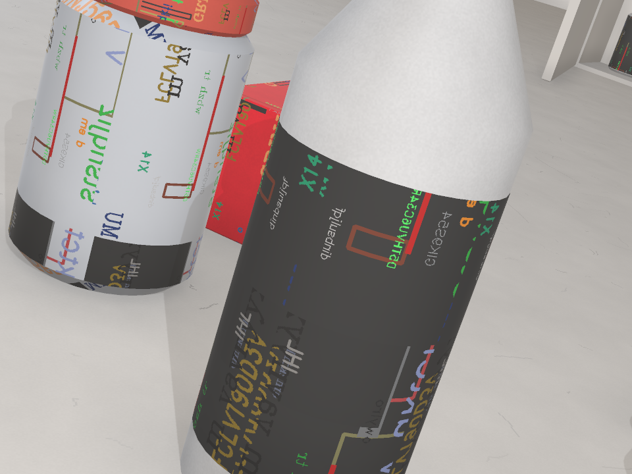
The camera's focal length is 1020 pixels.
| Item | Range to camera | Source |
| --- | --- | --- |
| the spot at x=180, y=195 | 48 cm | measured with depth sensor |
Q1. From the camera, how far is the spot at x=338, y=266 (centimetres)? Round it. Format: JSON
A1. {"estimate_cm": 31}

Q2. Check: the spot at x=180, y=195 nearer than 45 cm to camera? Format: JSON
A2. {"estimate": false}

